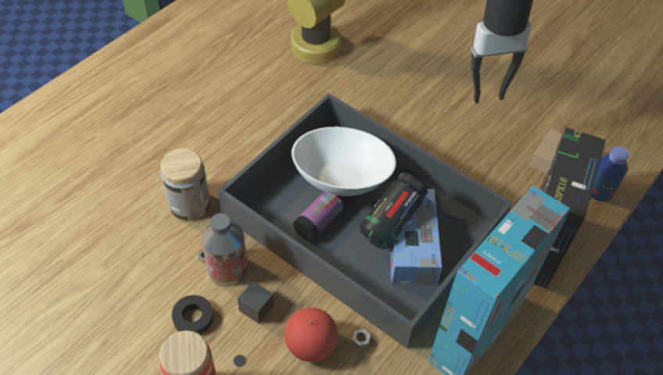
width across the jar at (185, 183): 7 cm
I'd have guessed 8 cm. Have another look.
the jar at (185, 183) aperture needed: 7 cm
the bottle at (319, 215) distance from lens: 125 cm
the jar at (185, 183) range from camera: 121 cm
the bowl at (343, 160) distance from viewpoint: 133 cm
